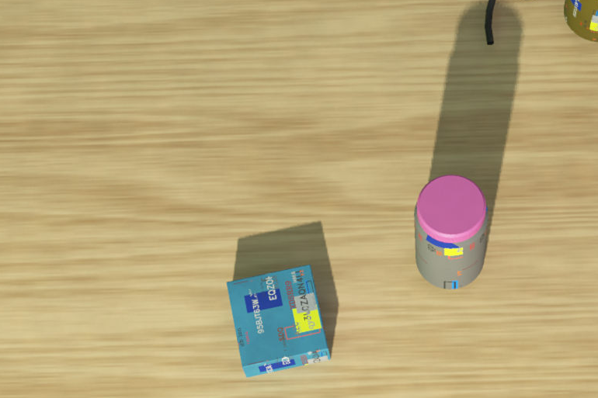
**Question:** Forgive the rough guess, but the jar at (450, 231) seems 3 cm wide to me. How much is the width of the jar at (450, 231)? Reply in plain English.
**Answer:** I'd estimate 6 cm.

